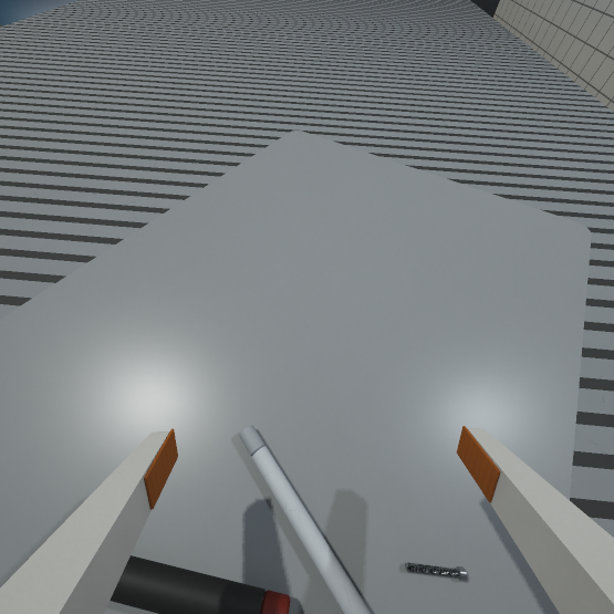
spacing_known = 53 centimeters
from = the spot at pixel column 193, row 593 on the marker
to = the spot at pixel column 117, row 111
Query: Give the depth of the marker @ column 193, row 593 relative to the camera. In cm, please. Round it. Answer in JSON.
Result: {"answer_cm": 11}
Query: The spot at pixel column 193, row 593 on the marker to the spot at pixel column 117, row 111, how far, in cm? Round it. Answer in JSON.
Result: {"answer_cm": 53}
